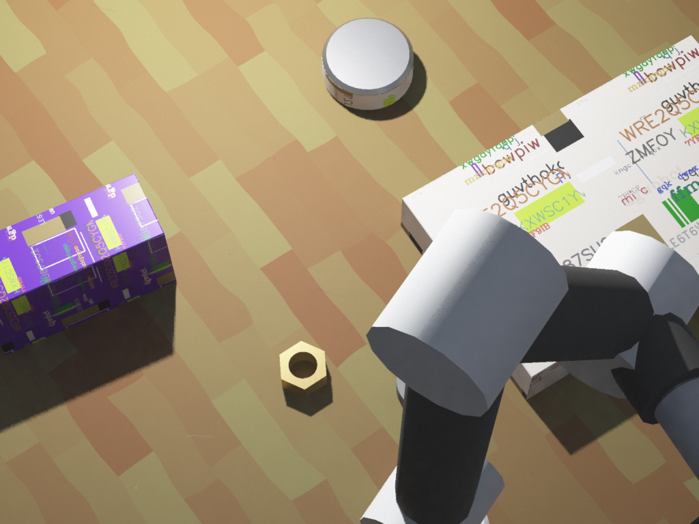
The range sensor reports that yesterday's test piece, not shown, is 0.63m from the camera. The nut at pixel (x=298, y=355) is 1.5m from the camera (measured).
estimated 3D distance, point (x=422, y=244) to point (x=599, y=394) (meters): 0.22
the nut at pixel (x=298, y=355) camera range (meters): 1.5
